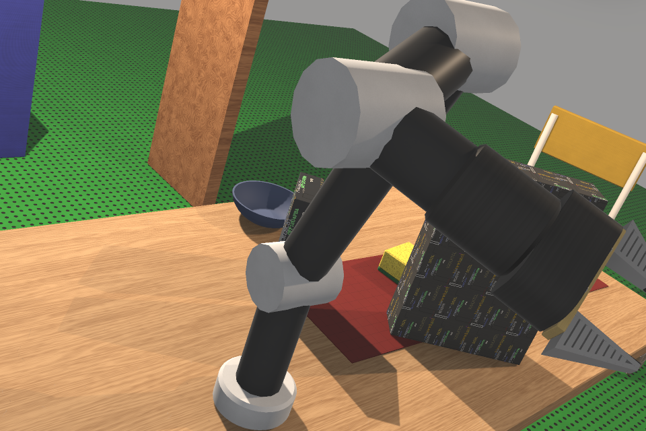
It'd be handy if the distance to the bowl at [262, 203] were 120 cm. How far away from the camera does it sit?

Around 125 cm

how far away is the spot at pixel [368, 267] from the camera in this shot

Around 117.7 cm

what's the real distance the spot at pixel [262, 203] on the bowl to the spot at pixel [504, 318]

Around 46.6 cm

